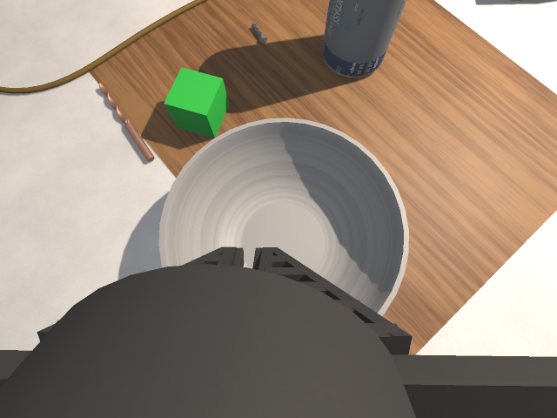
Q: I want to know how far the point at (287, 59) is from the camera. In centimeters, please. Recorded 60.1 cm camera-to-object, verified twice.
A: 60.1 centimetres
